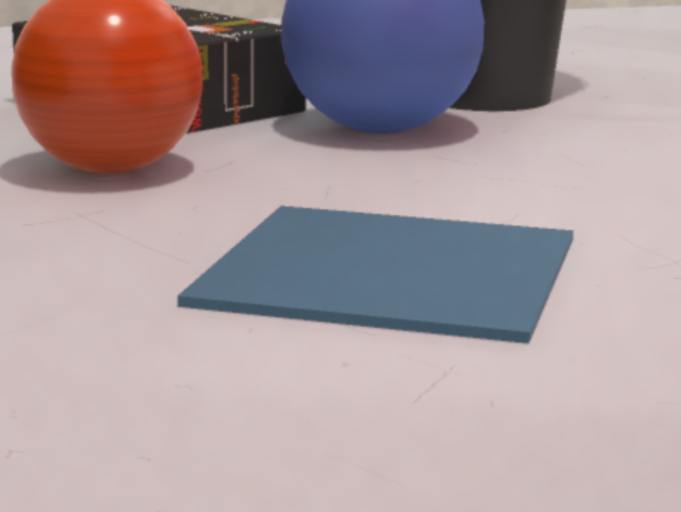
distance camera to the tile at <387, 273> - 36cm
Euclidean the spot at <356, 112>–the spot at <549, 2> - 10cm
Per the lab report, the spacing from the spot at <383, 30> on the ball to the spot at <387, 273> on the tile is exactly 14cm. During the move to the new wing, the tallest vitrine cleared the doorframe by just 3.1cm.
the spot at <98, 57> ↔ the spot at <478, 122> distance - 16cm
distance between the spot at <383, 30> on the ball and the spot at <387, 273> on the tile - 14cm
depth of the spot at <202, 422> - 29cm
